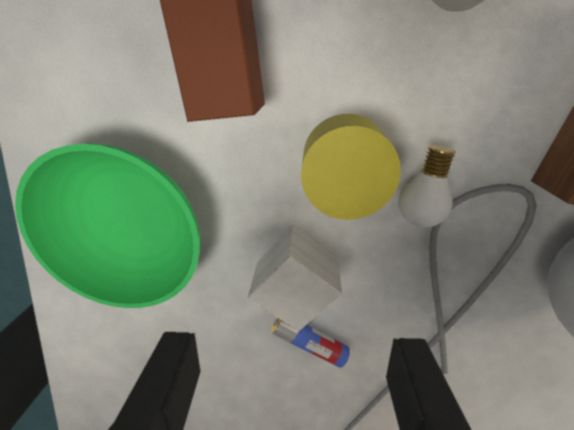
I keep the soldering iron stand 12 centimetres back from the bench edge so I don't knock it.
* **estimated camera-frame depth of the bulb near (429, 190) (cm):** 15.4
